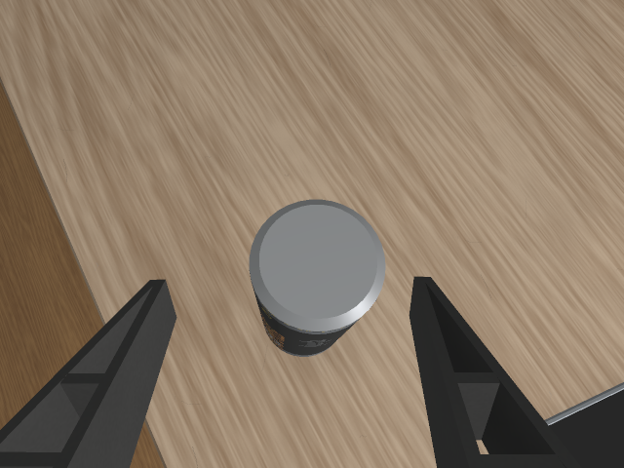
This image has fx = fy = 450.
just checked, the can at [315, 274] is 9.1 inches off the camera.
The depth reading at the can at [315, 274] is 9.1 inches.
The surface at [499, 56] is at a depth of 20.6 inches.
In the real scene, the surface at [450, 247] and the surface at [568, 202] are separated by 5.5 inches, point to point.
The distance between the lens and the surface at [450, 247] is 17.3 inches.
